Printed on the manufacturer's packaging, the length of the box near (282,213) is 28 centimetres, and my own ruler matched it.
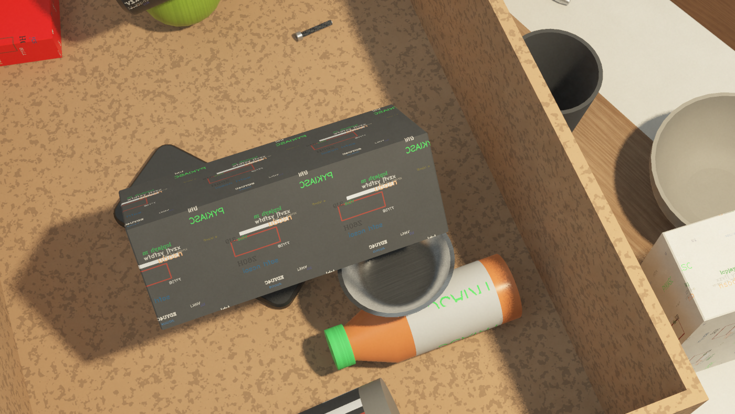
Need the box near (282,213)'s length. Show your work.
Actual span = 28.0 cm (from the question)
So the length is 28.0 cm.
